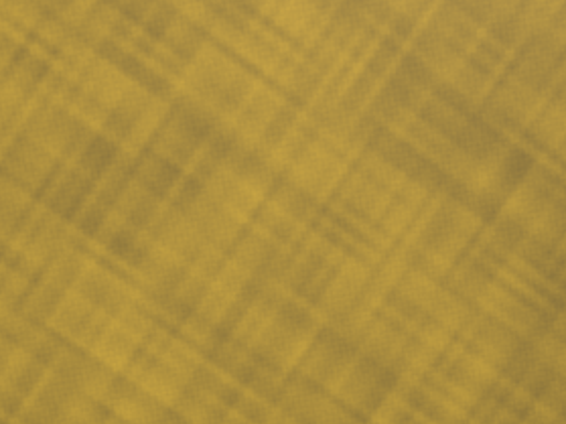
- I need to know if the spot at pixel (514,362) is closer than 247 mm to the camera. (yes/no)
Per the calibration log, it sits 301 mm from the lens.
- No
